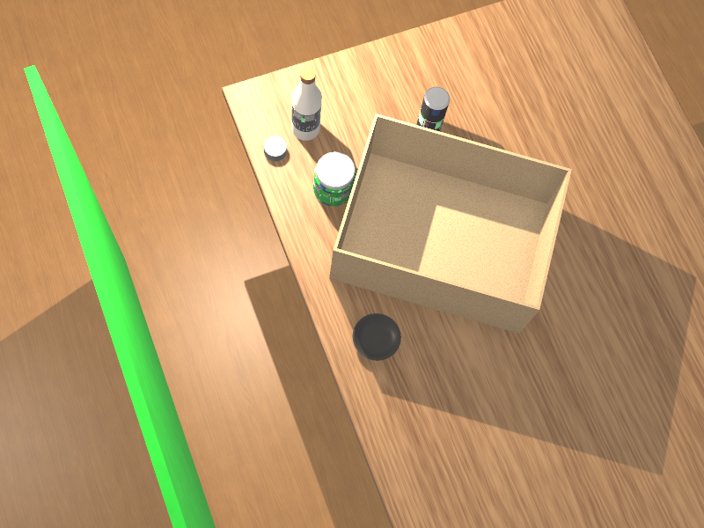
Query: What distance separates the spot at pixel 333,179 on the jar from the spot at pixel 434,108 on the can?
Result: Roughly 0.25 m
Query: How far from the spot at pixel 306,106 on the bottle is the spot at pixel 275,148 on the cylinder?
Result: Roughly 0.14 m
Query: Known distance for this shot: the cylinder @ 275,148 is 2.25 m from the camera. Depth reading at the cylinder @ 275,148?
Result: 2.25 m
